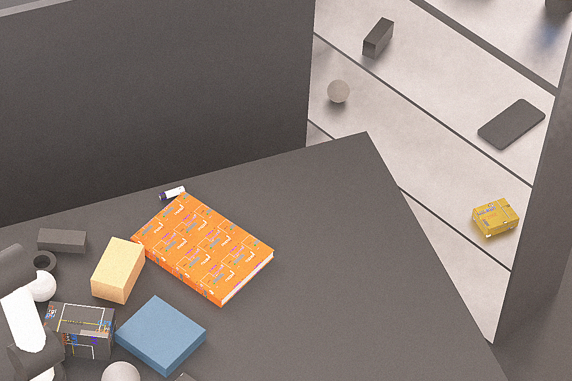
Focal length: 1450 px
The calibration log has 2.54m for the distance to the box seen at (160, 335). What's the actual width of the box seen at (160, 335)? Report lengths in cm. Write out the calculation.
Distance from the camera = 254.0 cm (from the question)
Opposite edges: (132, 315), (188, 355)
Apparent span = √((188 - 132)² + (355 - 315)²) = 69 px
Real span = distance from the camera × apparent span / focal length = 254.0 × 69 / 1450 = 12.1 cm
